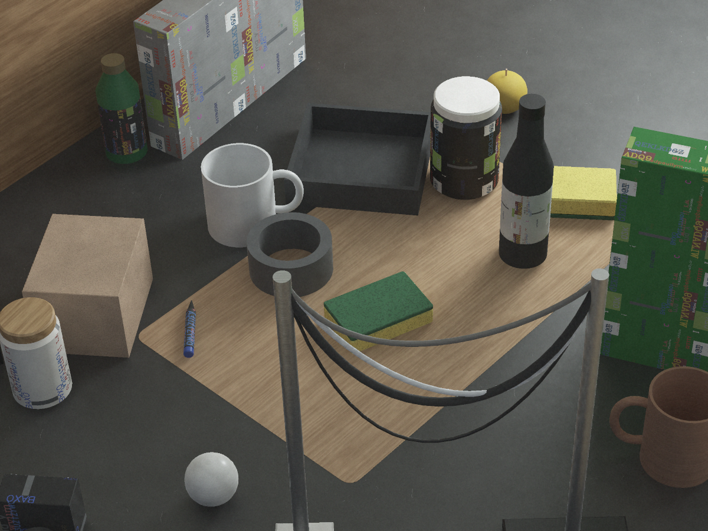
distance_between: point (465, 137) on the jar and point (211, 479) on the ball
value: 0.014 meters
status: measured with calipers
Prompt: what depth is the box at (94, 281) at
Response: Around 1.77 meters.

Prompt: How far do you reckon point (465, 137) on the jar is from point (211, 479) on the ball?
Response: I think there's been a mix-up: it looks like 0.58 meters, not 0.014 meters.

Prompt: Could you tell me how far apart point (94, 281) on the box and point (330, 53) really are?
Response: Around 0.65 meters.

